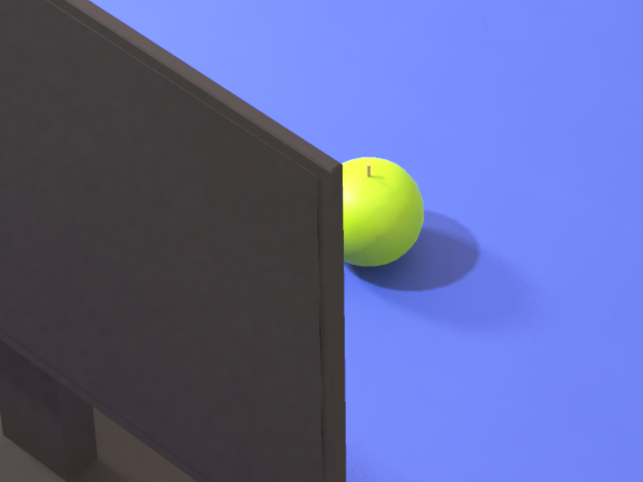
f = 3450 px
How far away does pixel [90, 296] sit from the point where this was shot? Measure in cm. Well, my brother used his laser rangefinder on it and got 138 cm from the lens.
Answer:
138 cm
